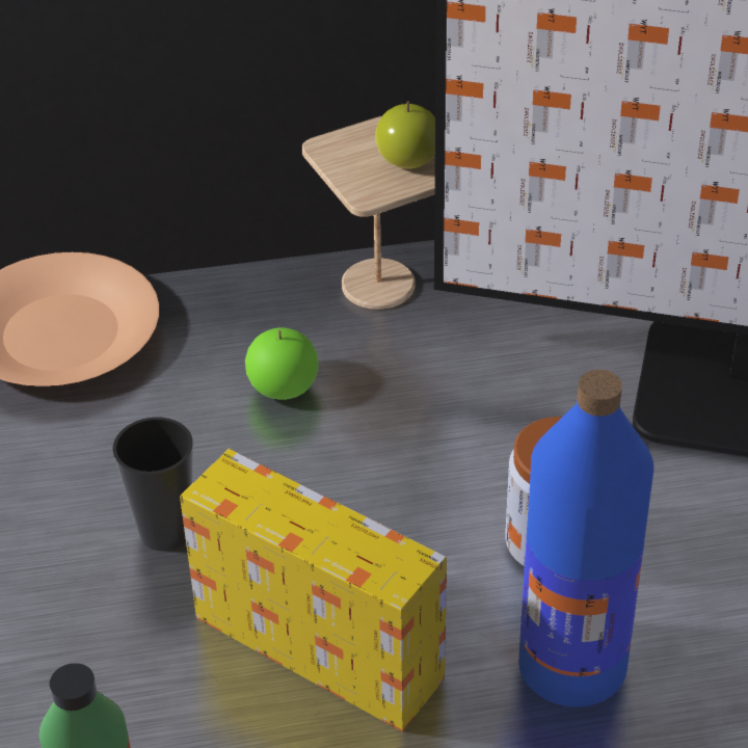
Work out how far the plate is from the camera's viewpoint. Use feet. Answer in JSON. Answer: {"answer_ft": 5.6}
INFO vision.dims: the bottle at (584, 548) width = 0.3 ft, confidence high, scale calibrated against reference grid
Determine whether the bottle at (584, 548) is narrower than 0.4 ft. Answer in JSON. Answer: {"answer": true}
